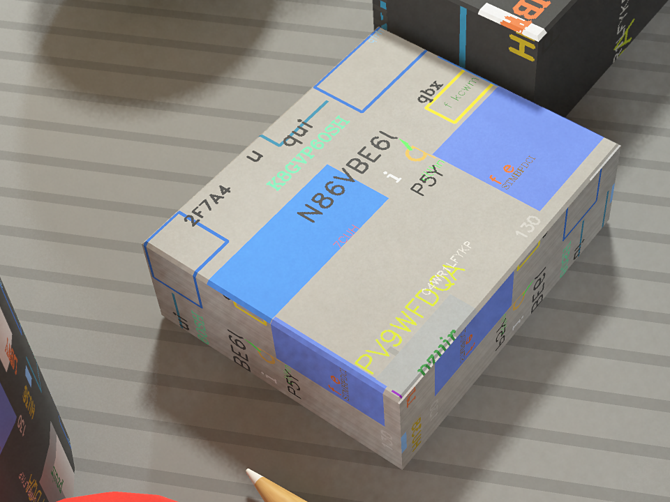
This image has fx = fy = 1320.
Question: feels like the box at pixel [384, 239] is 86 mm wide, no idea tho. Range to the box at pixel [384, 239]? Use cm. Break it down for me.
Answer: Actual span ≈ 7.3 cm
Endpoints: (267, 128), (515, 332)
Apparent span = √((515 - 267)² + (332 - 128)²) = 321 px
Depth = focal length · actual span / apparent span = 1320 · 7.3 / 321 = 30.0 cm
